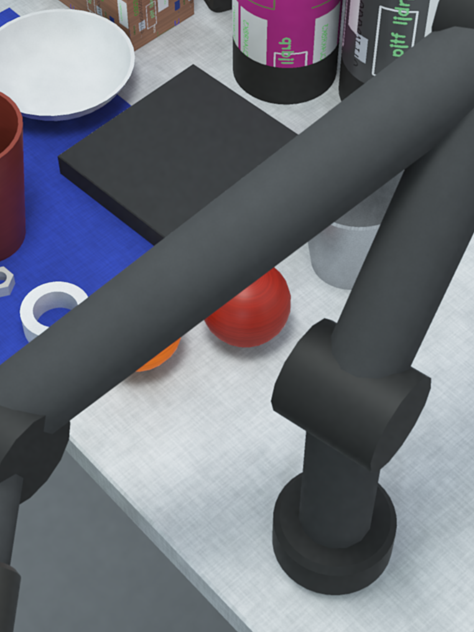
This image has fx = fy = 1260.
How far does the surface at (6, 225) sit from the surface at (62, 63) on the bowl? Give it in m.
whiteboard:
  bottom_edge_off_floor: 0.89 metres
about 0.215 metres
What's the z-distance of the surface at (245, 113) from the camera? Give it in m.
about 1.001 metres
